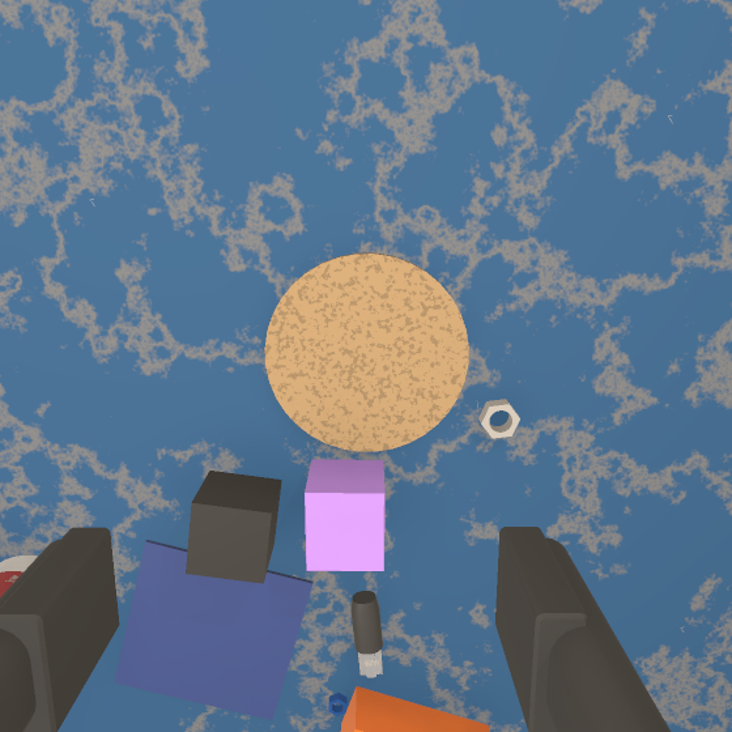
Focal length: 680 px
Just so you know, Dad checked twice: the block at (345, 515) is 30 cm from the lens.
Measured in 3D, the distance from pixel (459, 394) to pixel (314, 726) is 21 cm.
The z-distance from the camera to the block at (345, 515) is 30 cm.
